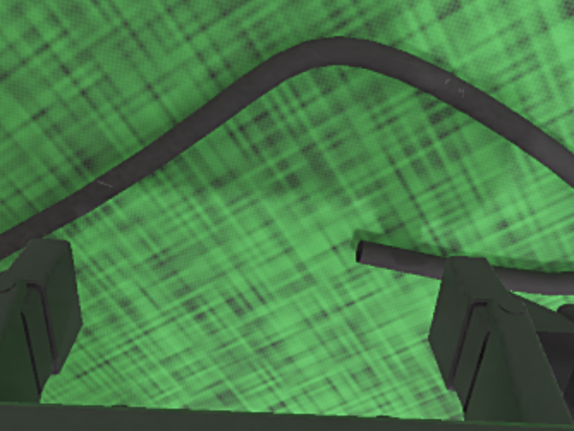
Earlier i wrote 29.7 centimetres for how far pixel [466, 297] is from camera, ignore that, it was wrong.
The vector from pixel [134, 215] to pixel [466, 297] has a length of 8.8 centimetres.
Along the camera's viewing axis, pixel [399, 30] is 11.9 centimetres out.
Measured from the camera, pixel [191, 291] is 15.4 centimetres away.
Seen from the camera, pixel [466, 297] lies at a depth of 10.7 centimetres.
